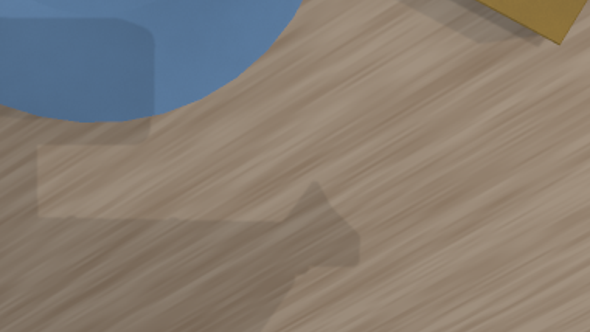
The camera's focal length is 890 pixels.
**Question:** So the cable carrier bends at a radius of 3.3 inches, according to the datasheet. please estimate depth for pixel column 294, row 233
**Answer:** 16.9 inches.

